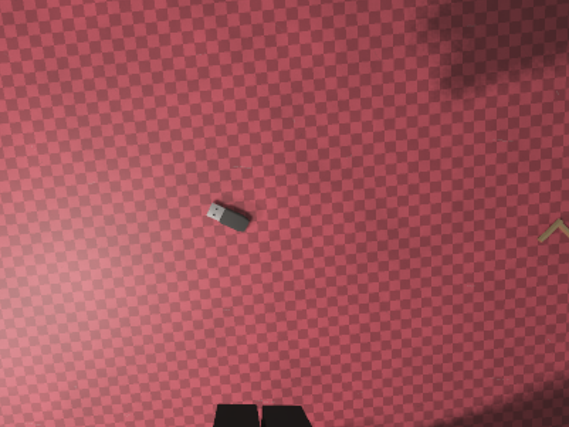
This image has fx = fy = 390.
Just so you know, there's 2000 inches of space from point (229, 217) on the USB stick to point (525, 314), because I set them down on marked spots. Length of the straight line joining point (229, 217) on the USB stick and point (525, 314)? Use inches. It looks closer to 11 inches, so I'd double-check that 2000 inches.
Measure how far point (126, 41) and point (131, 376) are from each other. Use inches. About 11.3 inches.
